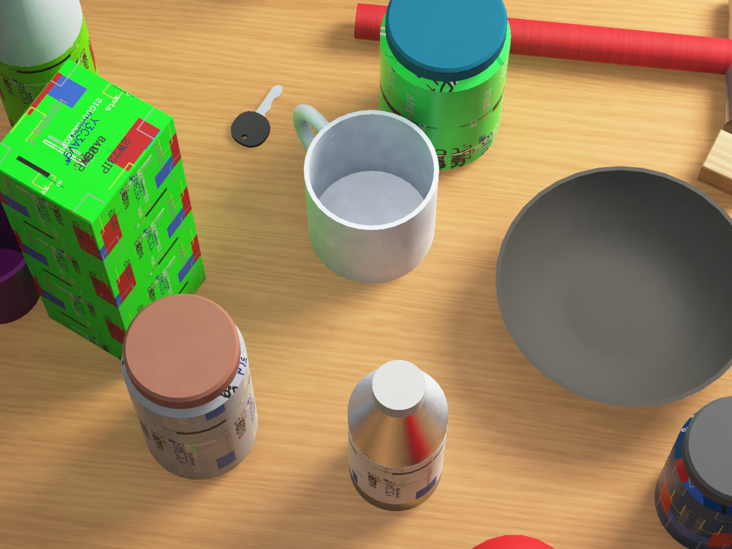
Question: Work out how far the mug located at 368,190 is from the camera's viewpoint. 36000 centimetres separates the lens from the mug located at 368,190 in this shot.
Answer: About 121.6 centimetres, going by the photo. Is 36000 centimetres a typo?

